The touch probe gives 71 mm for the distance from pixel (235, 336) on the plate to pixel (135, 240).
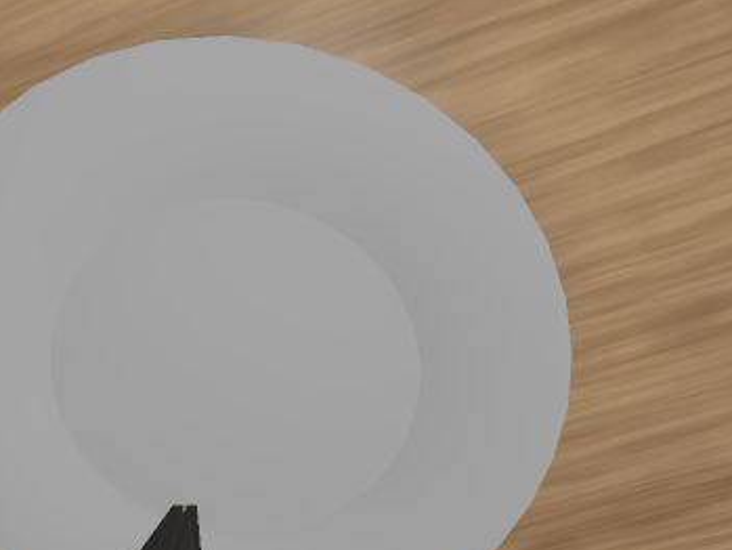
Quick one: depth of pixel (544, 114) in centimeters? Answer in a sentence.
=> Relative to the camera, pixel (544, 114) sits at a depth of 34.2 centimetres.
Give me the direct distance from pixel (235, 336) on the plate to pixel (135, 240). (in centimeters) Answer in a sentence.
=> The Euclidean distance from pixel (235, 336) on the plate to pixel (135, 240) measures 7.1 centimetres.
